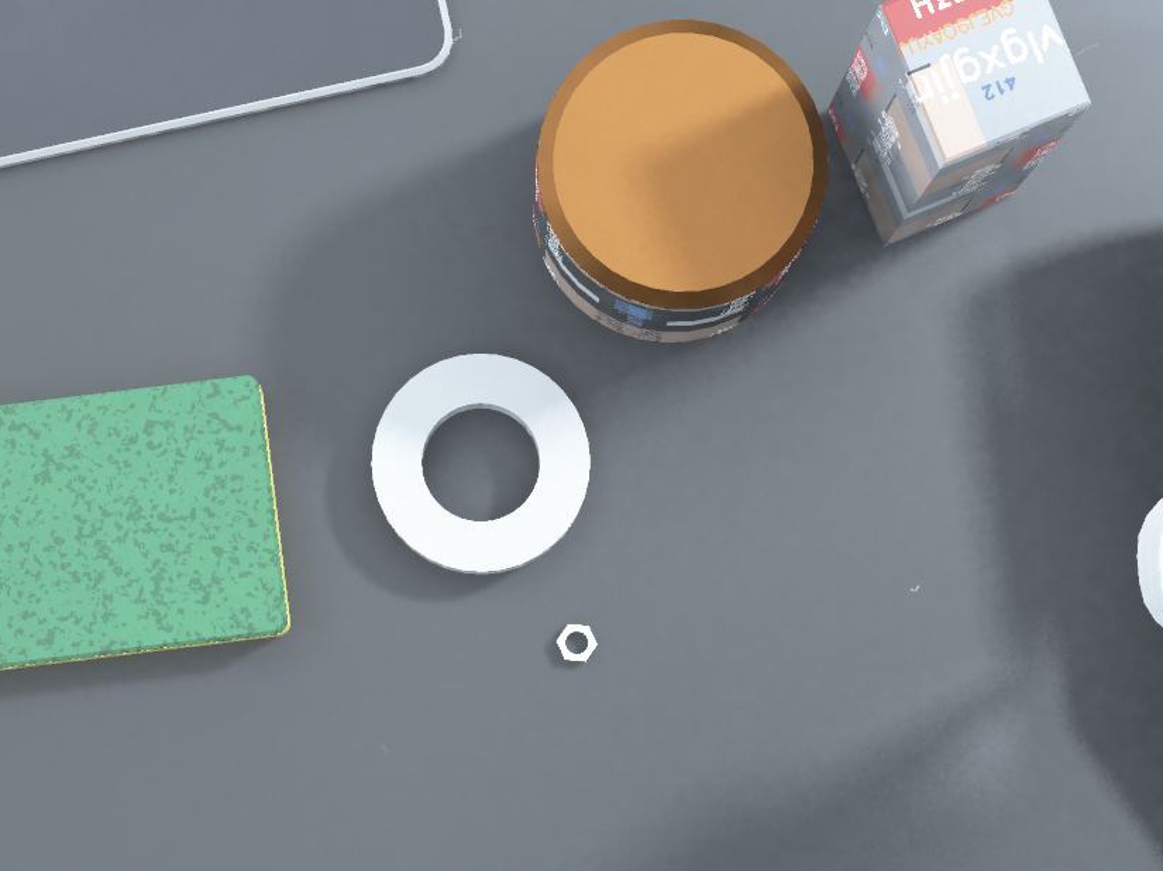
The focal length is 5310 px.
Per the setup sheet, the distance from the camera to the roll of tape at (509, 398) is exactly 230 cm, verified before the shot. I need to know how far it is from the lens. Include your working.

Distance ≈ 230.0 cm, as given
There's nothing to calculate: the depth is 230.0 cm.
